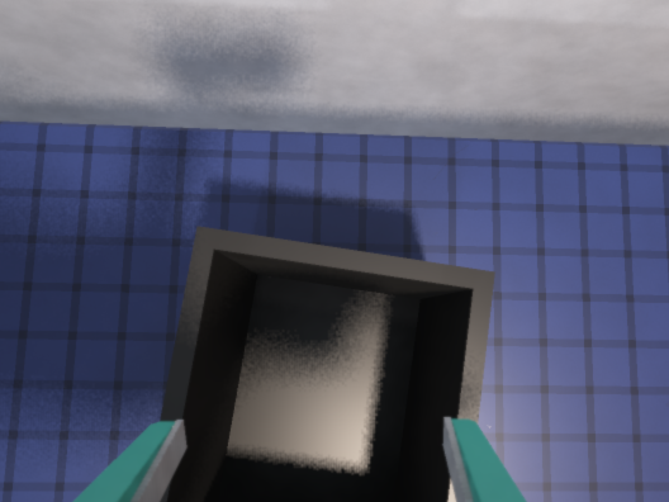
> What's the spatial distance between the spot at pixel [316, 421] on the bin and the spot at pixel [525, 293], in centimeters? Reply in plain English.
I get 9.9 cm.
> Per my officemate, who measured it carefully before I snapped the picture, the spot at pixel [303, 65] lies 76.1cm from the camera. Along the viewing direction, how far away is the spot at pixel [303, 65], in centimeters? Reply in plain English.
That's 76.1 cm.
